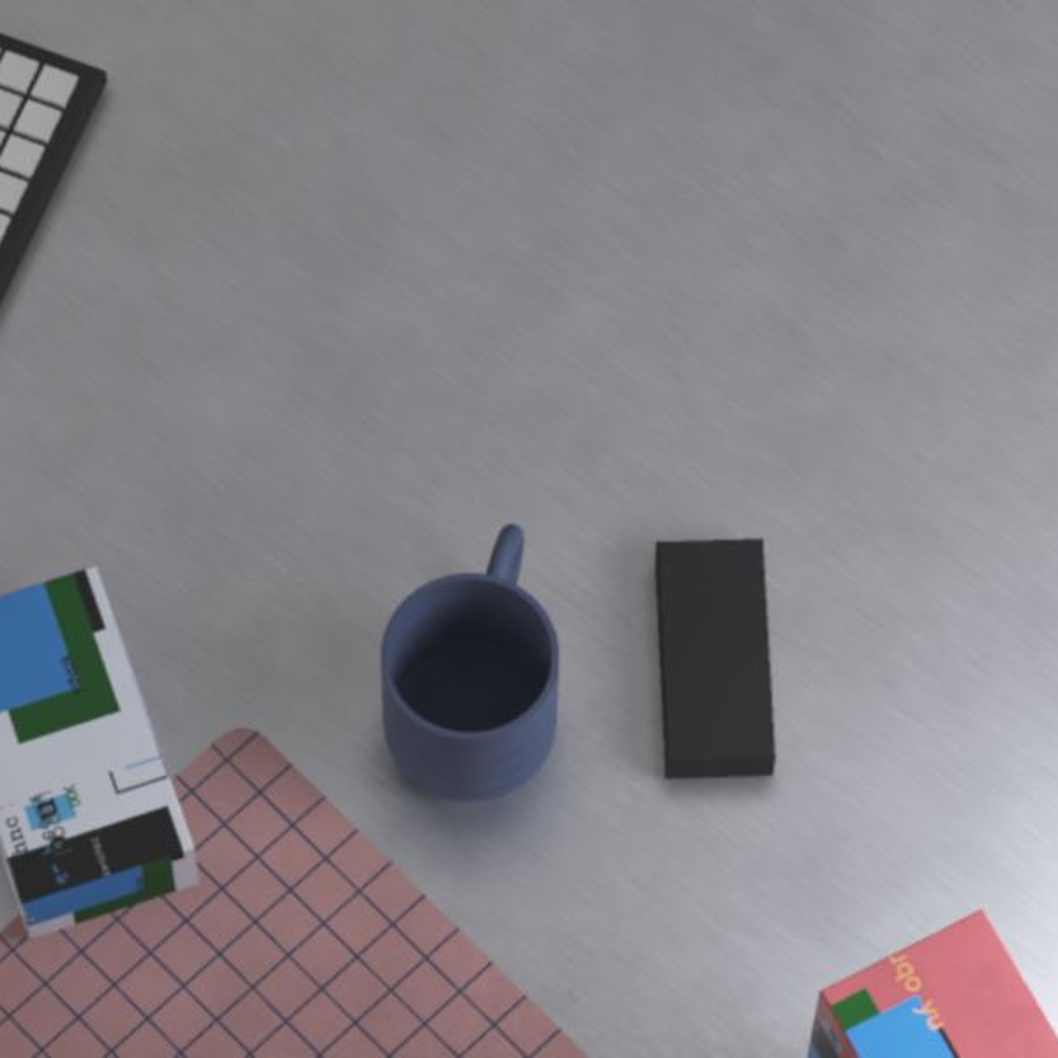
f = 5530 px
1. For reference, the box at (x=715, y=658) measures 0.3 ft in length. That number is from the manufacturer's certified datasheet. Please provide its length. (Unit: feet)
0.3
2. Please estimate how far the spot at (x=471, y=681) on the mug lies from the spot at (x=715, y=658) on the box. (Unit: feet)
0.3
